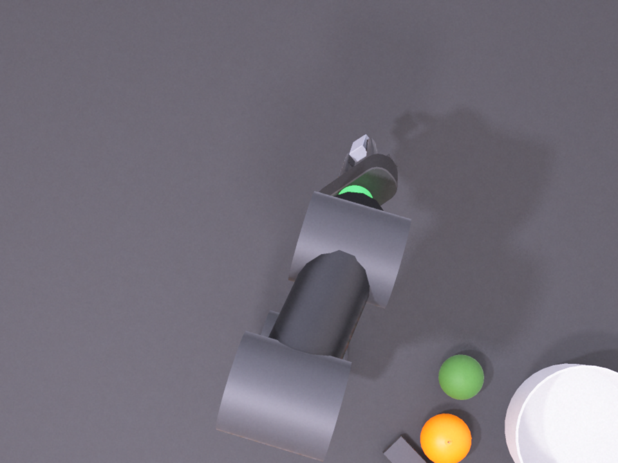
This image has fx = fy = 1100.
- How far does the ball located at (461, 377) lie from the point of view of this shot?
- 1.6 m.
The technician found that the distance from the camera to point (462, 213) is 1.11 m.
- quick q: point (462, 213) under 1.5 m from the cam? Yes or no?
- Yes.
